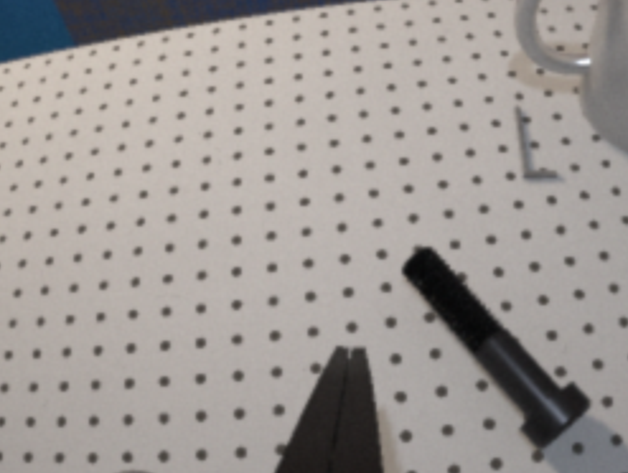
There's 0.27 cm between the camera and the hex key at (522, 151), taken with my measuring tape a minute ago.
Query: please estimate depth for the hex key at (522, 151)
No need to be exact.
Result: Roughly 0.27 metres. The 0.27 cm figure must have the wrong number or unit.
